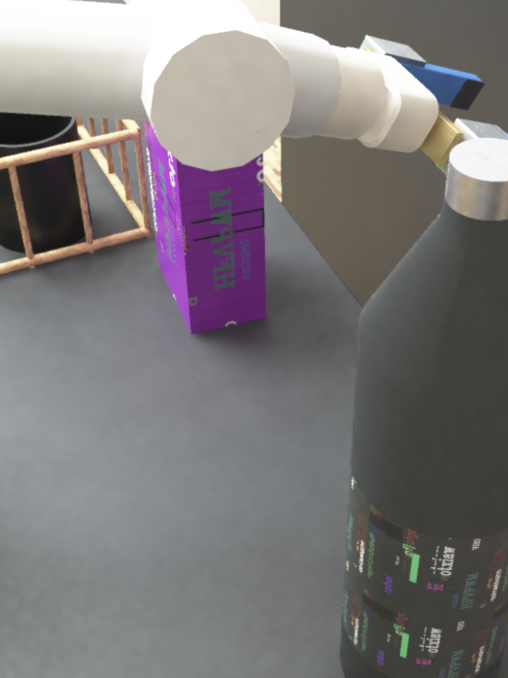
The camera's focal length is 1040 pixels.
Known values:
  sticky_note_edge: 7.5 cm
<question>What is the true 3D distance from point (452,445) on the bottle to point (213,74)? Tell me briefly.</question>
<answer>Close to 20 cm.</answer>
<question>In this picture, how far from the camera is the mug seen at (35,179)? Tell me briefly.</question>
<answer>Somewhere near 83.4 cm.</answer>
